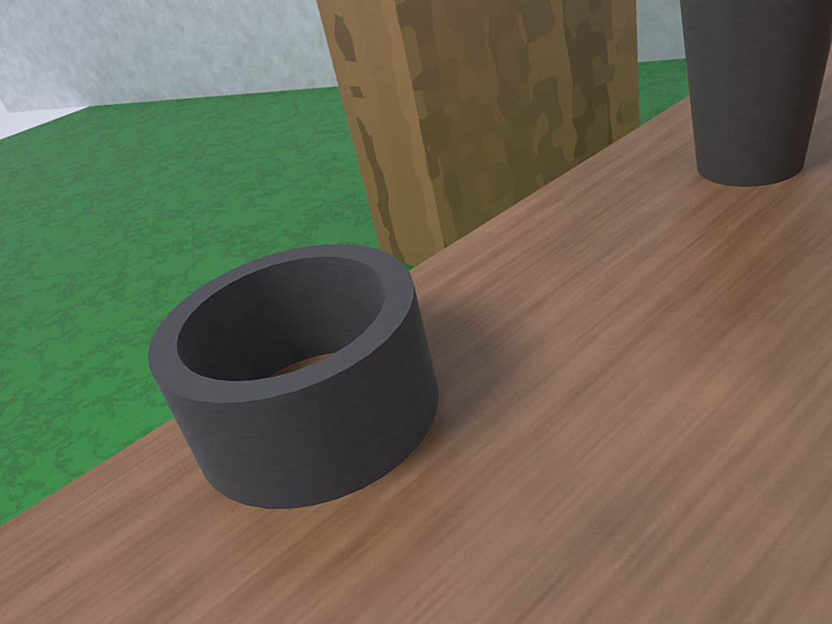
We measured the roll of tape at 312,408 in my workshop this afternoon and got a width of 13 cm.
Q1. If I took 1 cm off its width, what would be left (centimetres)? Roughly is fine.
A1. 12 cm

